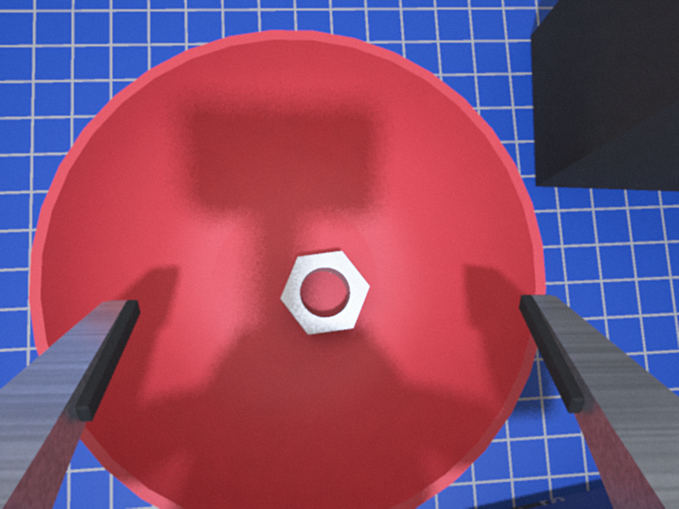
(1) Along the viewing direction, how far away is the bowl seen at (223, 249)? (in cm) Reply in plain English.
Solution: About 20 cm from the camera.
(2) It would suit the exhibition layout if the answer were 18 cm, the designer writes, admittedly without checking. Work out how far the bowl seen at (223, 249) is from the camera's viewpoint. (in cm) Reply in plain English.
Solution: It's 20 cm away.
